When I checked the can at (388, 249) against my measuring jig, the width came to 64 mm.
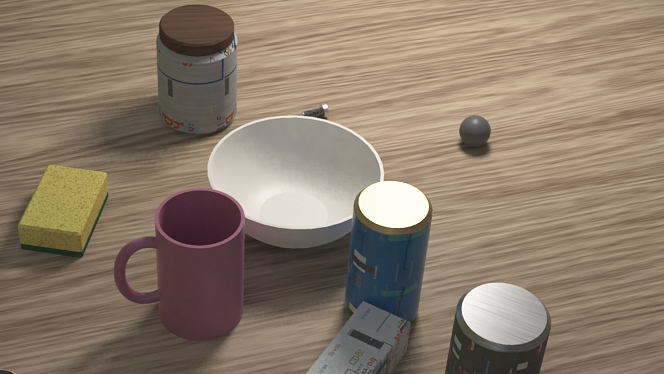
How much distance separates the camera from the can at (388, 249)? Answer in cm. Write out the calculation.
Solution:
Real size = 6.4 cm (given)
Edge pixels: (349, 246), (426, 254)
Size in the image = sqrt((426 - 349)^2 + (254 - 246)^2) = 77 px
Focal length ≈ 1260 px
Distance = focal length * real size / size in the image = 1260 * 6.4 / 77 = 104.7 cm
